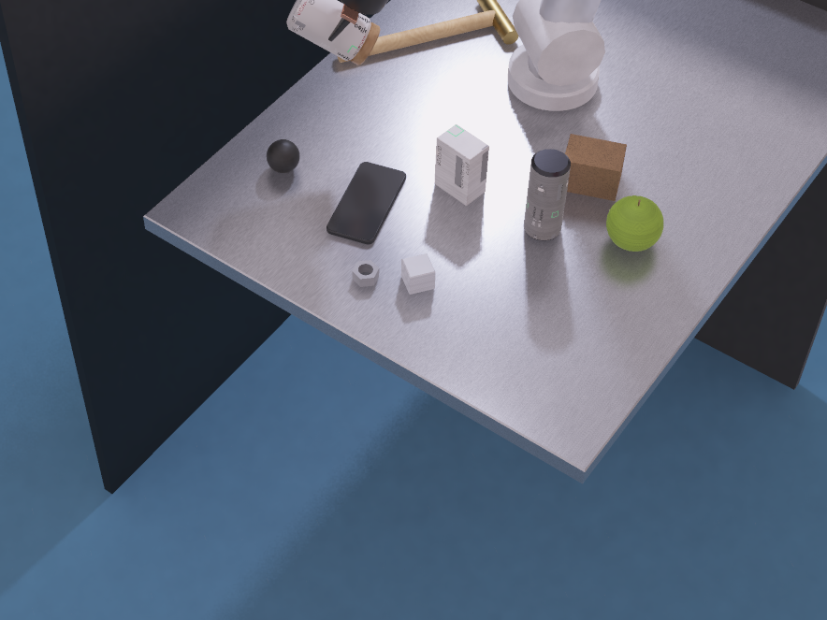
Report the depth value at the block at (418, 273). About 2.01 meters.
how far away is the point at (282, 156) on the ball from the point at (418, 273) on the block About 0.29 meters.
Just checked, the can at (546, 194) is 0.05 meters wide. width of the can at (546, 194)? 0.05 meters.
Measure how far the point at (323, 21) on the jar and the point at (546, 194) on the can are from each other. About 0.39 meters.
